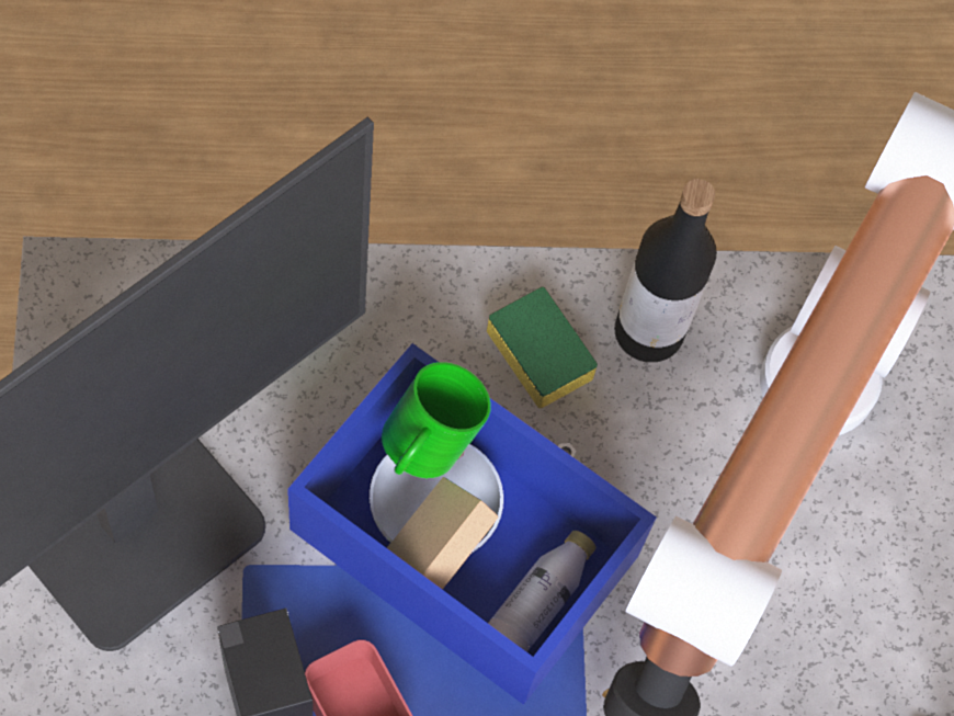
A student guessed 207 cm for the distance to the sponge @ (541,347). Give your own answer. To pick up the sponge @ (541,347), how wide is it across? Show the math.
Distance from the camera ≈ 208.8 cm
Endpoints: (511, 367), (570, 327)
Size in the image = √((570 - 511)² + (367 - 327)²) = 71 px
Focal length ≈ 1990 px
Real size = distance from the camera × size in the image / focal length = 208.8 × 71 / 1990 = 7.4 cm
